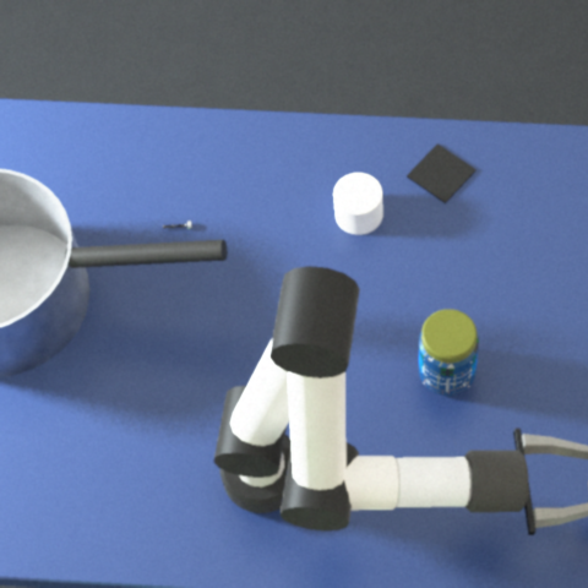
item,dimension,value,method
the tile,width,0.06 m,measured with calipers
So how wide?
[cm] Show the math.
True size ≈ 6.0 cm, as given
There's nothing to calculate: the width is 6.0 cm.
